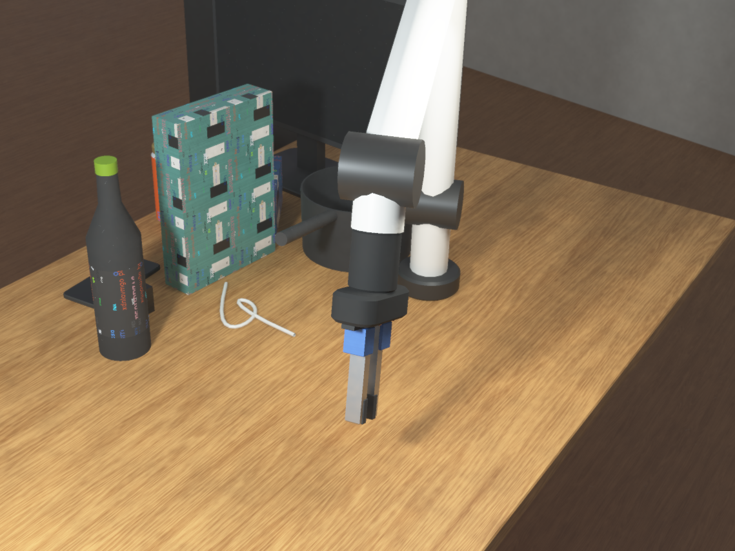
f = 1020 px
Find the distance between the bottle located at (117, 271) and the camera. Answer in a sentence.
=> The camera is separated from the bottle located at (117, 271) by 1.42 meters.
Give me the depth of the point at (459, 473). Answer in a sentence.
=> The depth of the point at (459, 473) is 1.3 meters.
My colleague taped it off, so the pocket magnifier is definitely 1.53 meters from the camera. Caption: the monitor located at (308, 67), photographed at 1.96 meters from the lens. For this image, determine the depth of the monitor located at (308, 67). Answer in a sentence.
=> The z-distance from the camera to the monitor located at (308, 67) is 1.96 meters.
